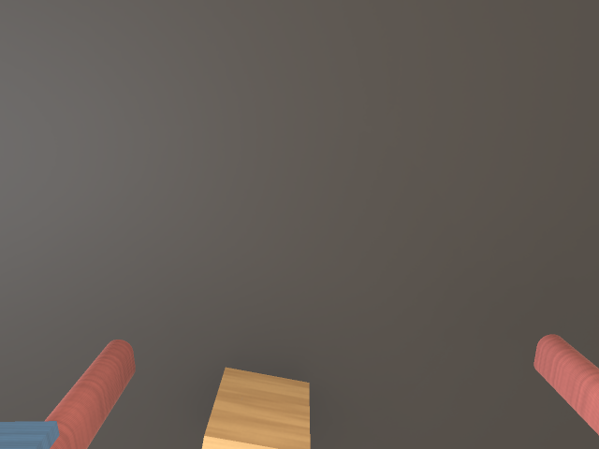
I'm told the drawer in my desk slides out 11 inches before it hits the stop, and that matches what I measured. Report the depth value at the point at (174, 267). 4.3 inches from the camera.
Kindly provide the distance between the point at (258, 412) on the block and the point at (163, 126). My estimate is 3.1 inches.
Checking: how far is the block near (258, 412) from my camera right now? I'd estimate 4.1 inches.
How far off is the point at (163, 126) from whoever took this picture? Estimated at 3.9 inches.
